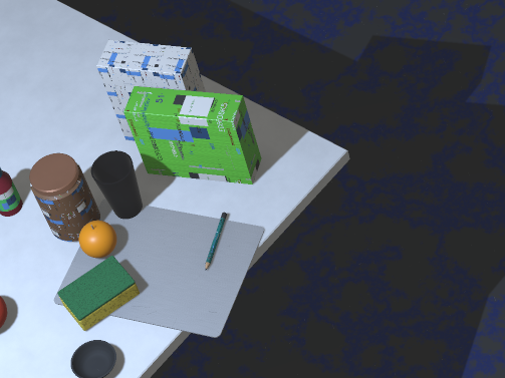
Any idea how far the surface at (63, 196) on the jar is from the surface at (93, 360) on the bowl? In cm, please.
28 cm.
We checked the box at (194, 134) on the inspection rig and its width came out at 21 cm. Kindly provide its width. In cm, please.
21 cm.
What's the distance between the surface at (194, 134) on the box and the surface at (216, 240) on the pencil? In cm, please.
18 cm.
